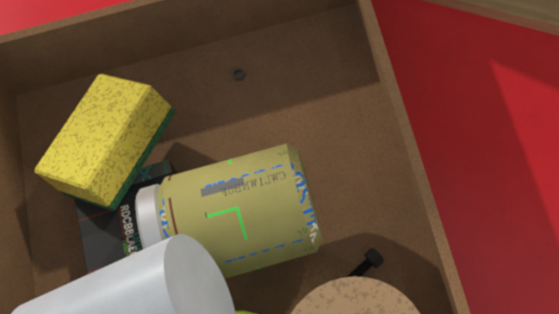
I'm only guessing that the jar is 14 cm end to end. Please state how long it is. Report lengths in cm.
My estimate is 11.3 cm.
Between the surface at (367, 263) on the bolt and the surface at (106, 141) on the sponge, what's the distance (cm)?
Just about 20.2 cm.
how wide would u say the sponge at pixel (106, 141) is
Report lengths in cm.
It measures about 6.4 cm.
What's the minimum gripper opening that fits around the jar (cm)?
7.4 cm wide.
